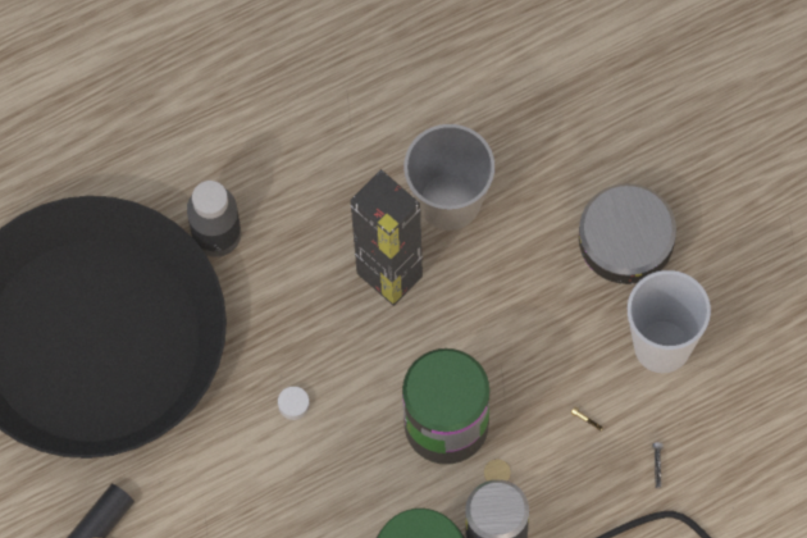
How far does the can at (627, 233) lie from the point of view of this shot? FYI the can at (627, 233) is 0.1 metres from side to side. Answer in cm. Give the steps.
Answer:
Actual size = 10.0 cm (as stated)
Opposite edges: (579, 233), (675, 233)
Size in pixels = 675 - 579 = 96 px
Focal length ≈ 3630 px
Distance = focal length * actual size / size in pixels = 3630 * 10.0 / 96 = 378.1 cm
